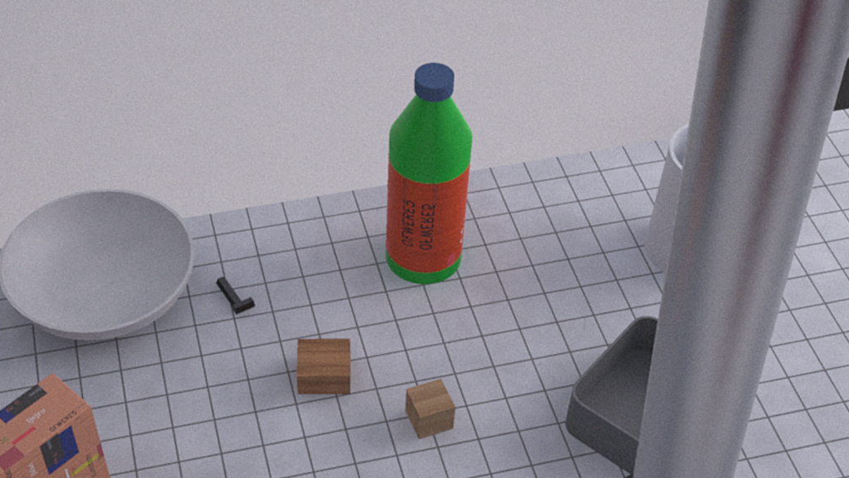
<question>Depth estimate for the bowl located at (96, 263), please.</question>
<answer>109.5cm.</answer>
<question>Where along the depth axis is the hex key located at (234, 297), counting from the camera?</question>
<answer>106.7cm.</answer>
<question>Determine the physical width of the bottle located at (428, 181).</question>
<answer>6.4cm.</answer>
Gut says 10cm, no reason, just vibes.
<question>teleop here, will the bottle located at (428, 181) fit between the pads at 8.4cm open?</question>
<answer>Yes.</answer>
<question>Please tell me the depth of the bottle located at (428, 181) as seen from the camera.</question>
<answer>99.6cm.</answer>
